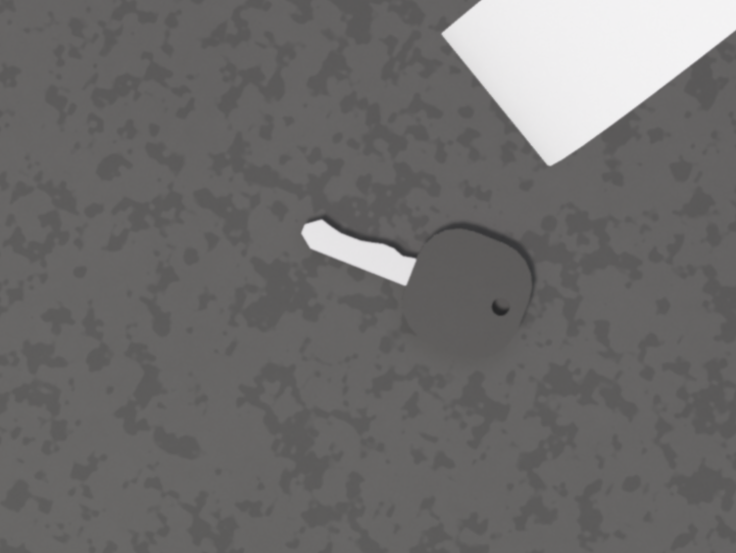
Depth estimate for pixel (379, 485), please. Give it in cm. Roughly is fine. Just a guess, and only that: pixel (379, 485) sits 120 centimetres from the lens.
101 centimetres
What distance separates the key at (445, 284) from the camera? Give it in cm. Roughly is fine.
100 centimetres
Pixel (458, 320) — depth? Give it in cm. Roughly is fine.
100 centimetres
